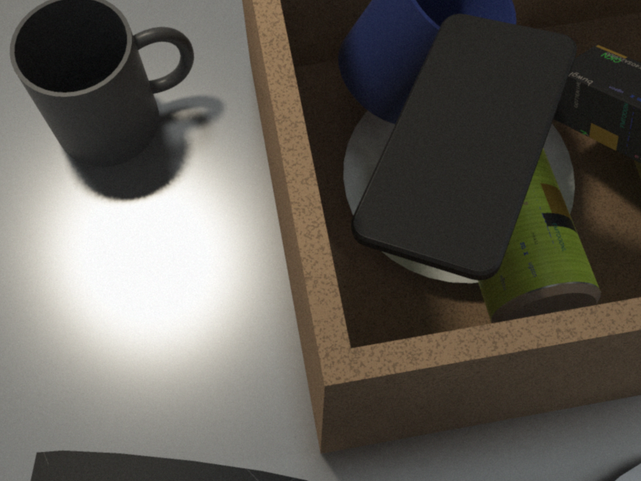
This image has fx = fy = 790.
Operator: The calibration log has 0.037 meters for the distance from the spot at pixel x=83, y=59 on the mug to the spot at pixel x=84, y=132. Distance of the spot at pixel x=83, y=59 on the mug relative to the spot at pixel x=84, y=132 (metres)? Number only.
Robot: 0.037
